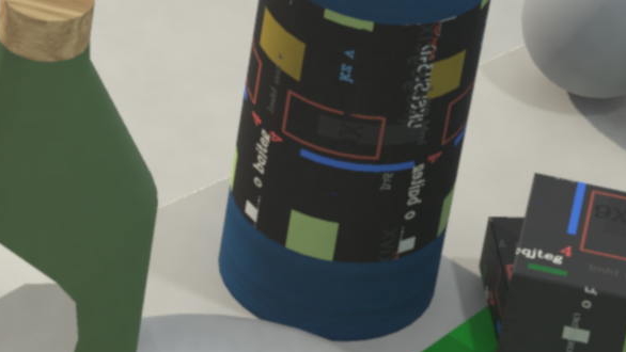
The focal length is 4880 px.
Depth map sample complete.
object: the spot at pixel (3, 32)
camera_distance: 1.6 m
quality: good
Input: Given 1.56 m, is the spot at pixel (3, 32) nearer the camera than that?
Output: nope
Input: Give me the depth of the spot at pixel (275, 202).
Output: approximately 1.96 m
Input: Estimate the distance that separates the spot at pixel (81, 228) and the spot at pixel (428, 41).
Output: approximately 0.32 m
